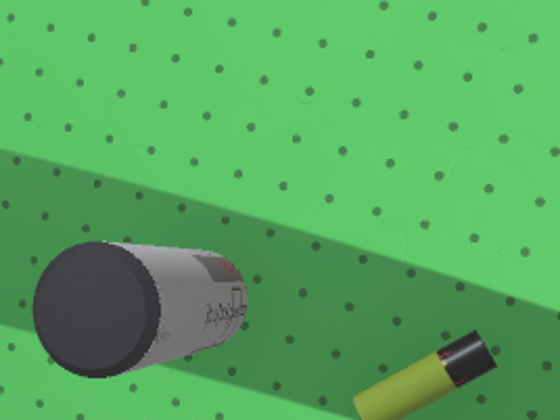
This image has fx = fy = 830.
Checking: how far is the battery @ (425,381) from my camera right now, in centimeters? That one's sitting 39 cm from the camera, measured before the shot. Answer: 39 cm.
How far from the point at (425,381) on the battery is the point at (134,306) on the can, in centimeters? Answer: 15.6 cm.
